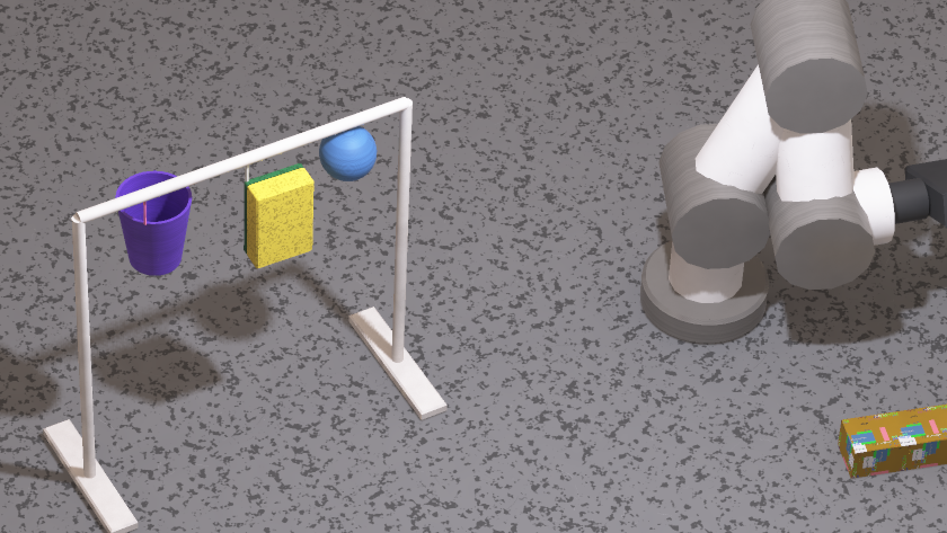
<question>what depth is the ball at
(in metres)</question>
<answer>About 4.15 metres.</answer>
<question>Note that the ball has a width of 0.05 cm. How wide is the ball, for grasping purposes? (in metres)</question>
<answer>Roughly 0.05 metres. The 0.05 cm figure must have the wrong number or unit.</answer>
